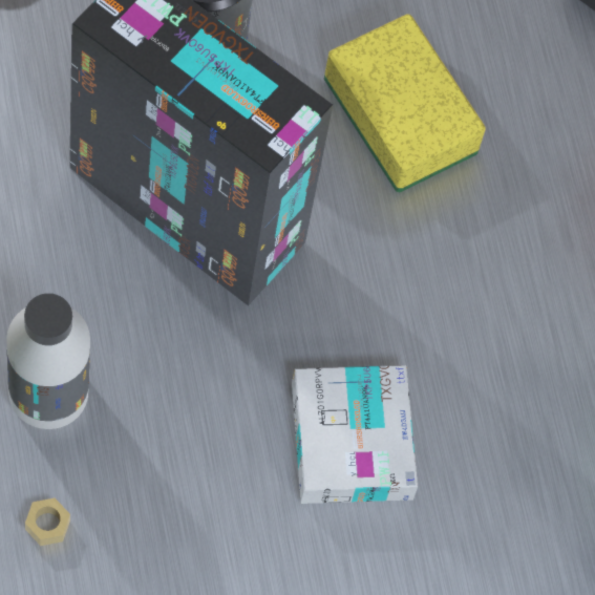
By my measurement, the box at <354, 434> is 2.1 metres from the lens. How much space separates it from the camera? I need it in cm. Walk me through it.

Depth = 210.0 cm, as given
No estimate is needed, so the answer is 210.0 cm.
